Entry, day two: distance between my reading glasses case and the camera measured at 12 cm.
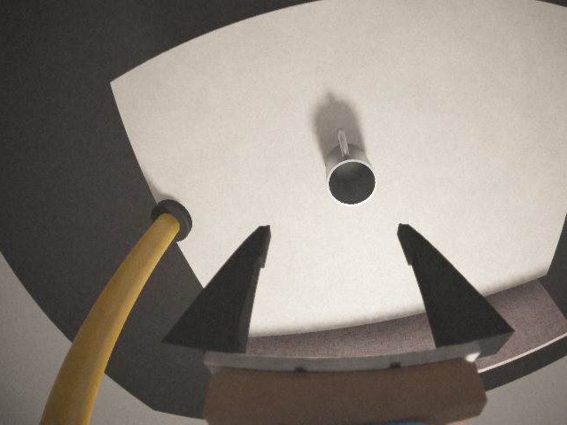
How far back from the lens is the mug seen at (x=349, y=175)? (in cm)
44.5
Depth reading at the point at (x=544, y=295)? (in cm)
51.4
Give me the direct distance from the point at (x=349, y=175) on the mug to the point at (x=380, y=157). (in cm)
6.1
